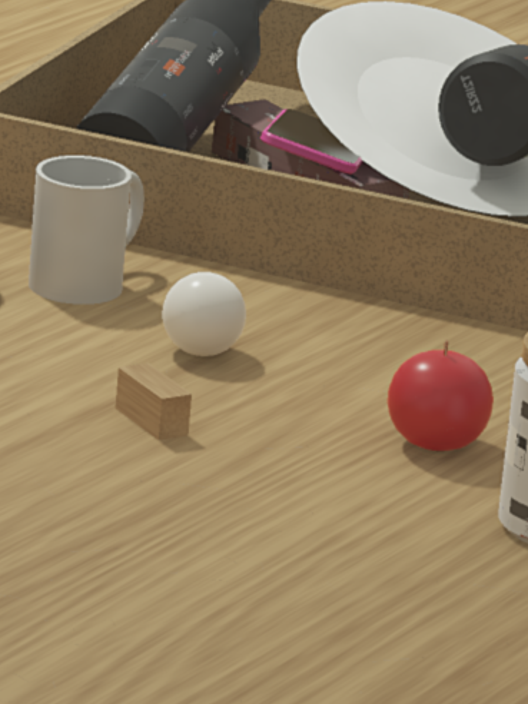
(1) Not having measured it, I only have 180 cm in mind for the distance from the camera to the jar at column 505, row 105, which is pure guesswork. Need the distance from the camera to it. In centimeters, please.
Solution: 320
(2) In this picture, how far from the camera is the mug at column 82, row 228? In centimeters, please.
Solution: 301
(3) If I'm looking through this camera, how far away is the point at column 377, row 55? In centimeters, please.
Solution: 333
